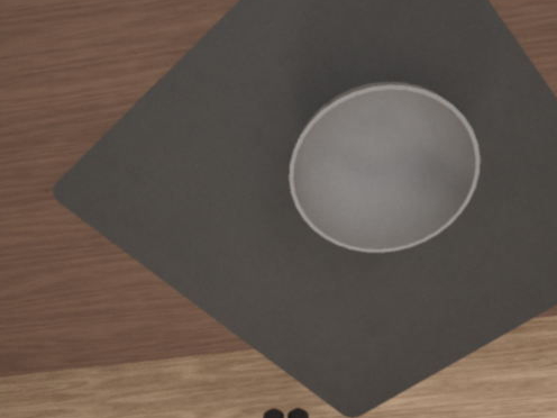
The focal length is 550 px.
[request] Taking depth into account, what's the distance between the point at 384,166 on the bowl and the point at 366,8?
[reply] About 12.7 centimetres, straight-line.
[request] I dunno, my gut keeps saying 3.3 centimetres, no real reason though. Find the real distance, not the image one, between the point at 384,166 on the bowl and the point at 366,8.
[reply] About 12.7 centimetres, straight-line.
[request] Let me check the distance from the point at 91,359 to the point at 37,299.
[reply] Around 8.9 centimetres, point to point.
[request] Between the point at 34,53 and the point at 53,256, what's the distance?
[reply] Close to 18.9 centimetres.
